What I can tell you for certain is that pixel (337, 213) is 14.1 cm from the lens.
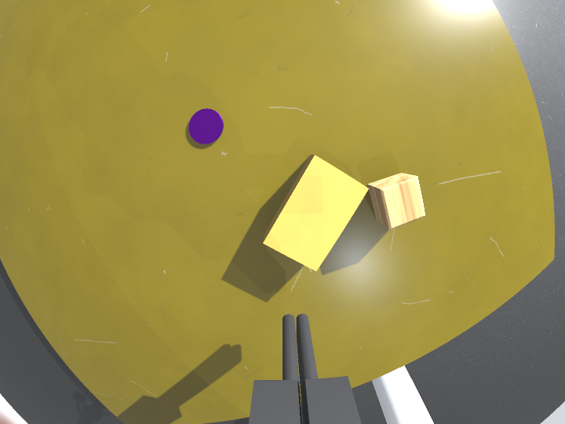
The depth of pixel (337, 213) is 14.1 cm.
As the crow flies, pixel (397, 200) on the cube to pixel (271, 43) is 12.1 cm.
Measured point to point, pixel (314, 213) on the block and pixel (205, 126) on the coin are 8.3 cm apart.
